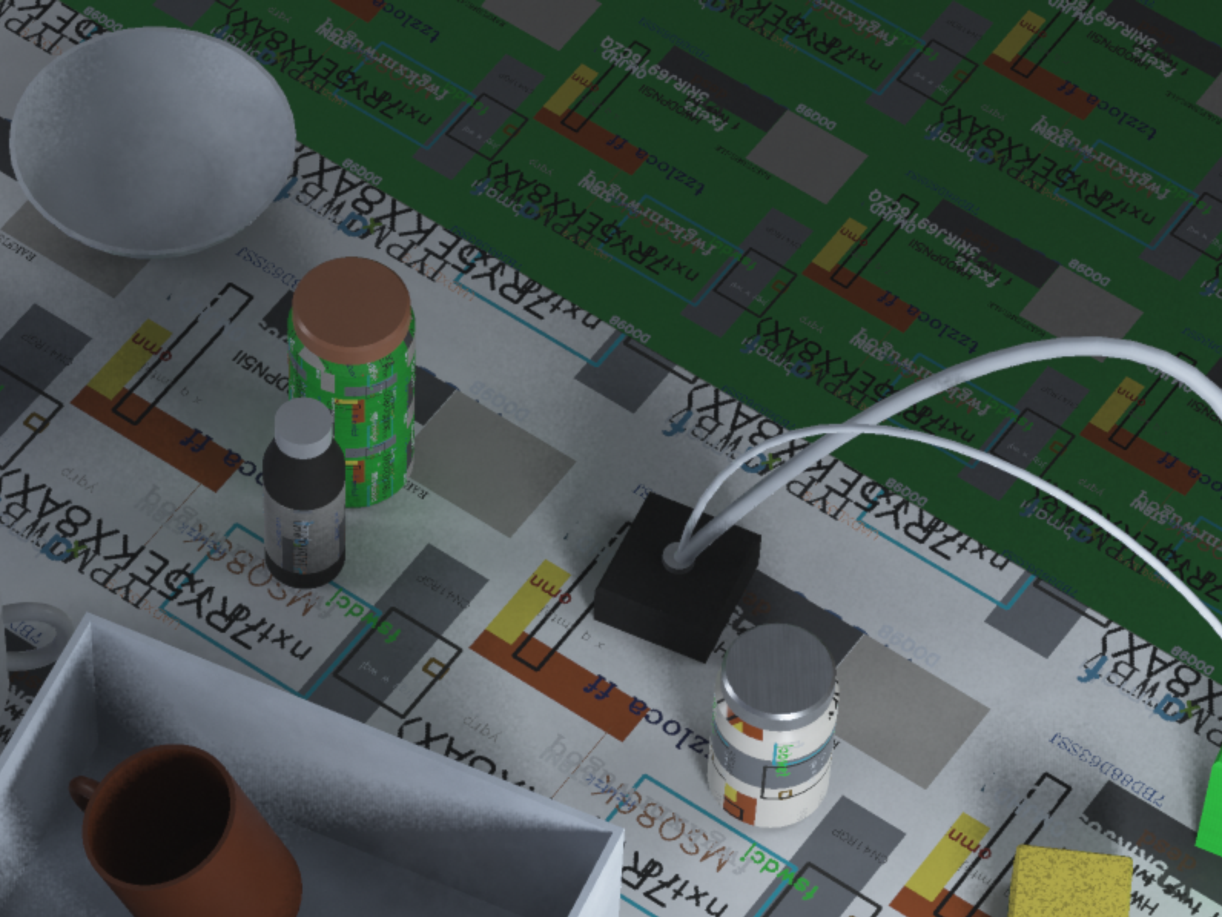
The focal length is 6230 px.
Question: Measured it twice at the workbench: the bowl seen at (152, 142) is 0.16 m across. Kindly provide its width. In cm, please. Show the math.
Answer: Real size ≈ 16.0 cm (as stated)
No estimate is needed, so the answer is 16.0 cm.
